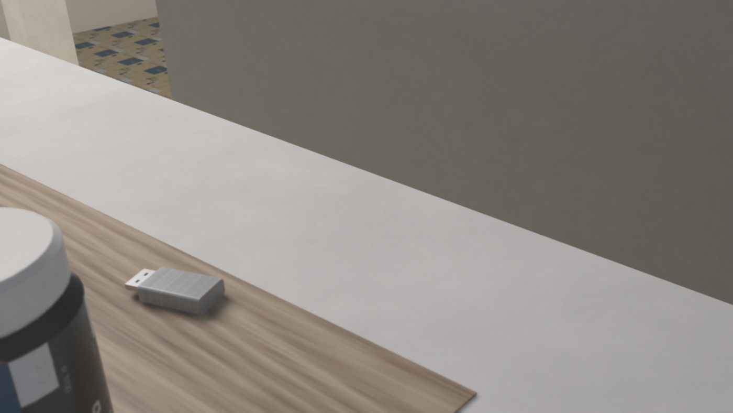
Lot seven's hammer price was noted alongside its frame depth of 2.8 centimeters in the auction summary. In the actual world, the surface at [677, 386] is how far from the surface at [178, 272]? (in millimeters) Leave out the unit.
212
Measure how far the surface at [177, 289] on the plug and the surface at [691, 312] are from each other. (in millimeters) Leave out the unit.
215
